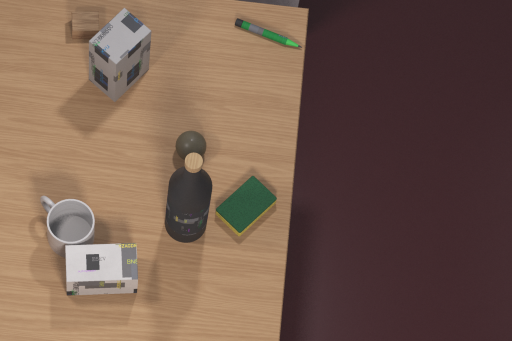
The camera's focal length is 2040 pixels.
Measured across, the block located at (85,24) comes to 0.05 metres.
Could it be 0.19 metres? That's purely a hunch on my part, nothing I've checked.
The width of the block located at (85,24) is 0.05 metres.
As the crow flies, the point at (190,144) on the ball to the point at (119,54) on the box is 0.21 metres.
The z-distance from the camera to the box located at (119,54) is 3.63 metres.
